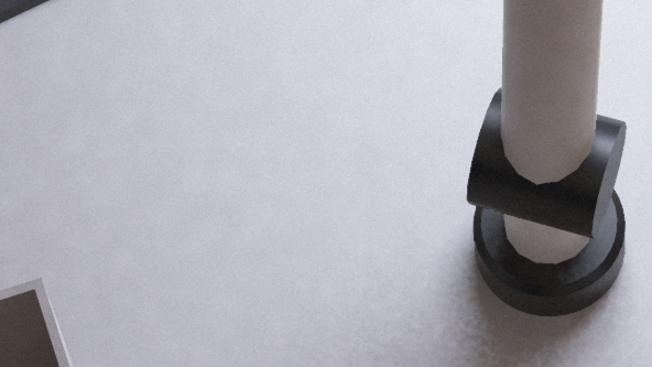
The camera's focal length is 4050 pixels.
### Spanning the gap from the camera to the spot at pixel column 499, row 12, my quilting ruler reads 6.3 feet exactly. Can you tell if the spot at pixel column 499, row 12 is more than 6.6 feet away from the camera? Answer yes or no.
No.

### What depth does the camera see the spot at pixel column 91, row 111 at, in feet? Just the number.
6.3

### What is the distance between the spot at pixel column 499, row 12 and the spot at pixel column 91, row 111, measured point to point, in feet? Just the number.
0.7

